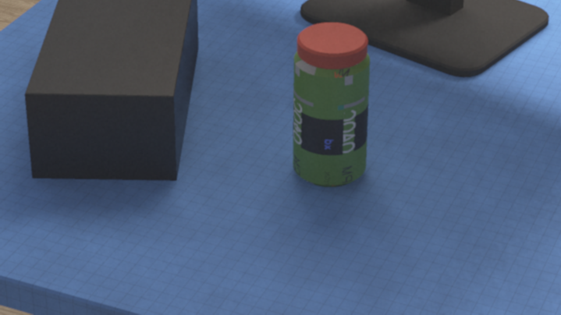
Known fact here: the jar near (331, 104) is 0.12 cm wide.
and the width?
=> It looks closer to 6 cm, so I'd double-check that 0.12 cm.
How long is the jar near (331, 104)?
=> 14 cm
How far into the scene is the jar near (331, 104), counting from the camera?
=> 125 cm
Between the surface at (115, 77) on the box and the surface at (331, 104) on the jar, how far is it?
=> 19 cm
